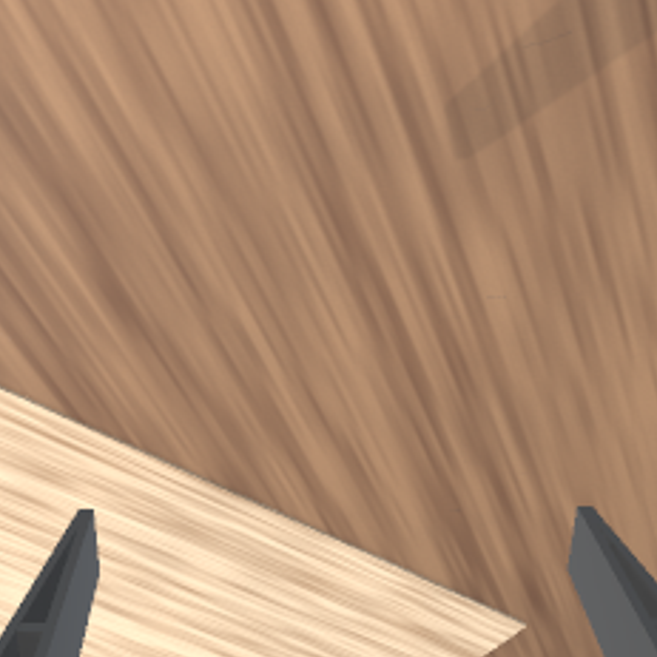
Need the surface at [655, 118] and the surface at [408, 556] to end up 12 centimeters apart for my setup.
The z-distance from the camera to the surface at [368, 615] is 27 centimeters.
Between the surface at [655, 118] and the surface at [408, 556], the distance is 13.6 centimeters.
